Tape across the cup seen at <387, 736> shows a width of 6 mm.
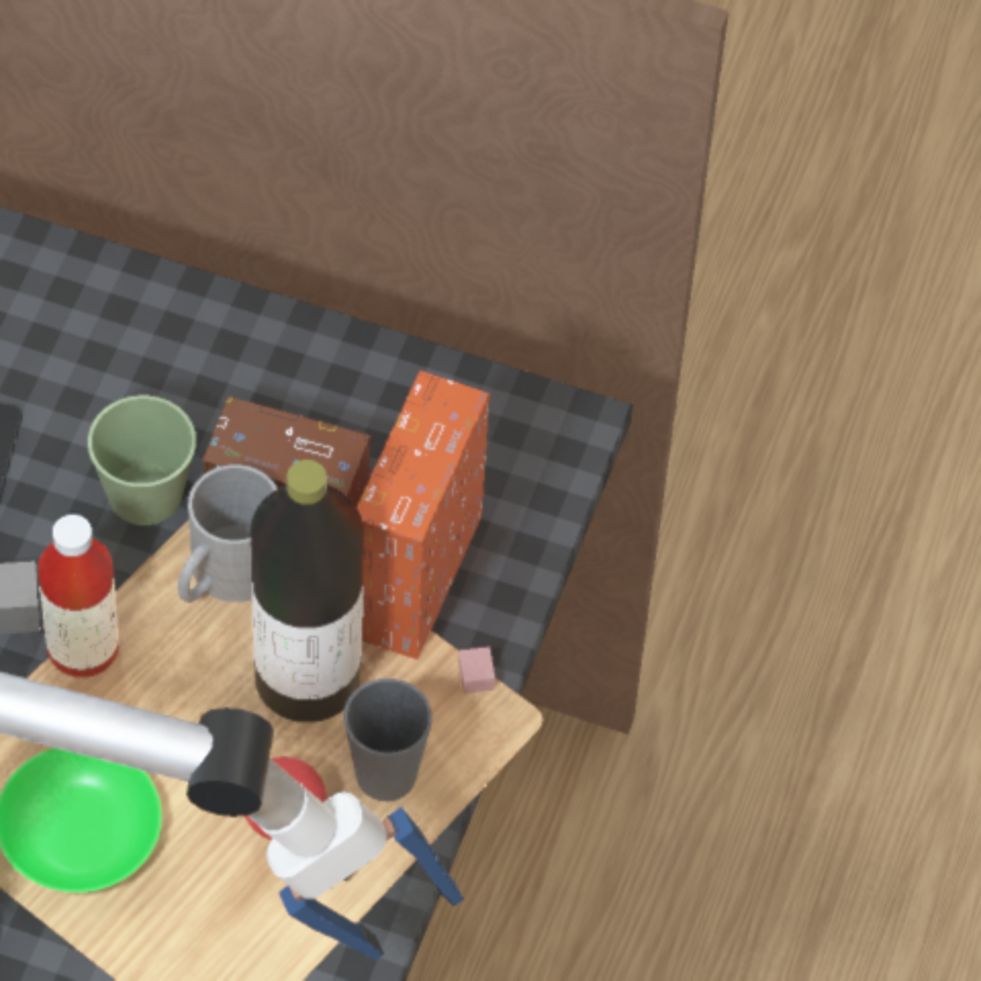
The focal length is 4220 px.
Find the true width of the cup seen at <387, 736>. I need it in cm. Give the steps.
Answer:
6 mm can't be right, so I'll go by the picture.
Depth ≈ 339.0 cm
Edge pixels: (348, 739), (426, 739)
Span in the image = 426 - 348 = 78 px
True span = depth · span in the image / focal length = 339.0 · 78 / 4220 = 6.3 cm
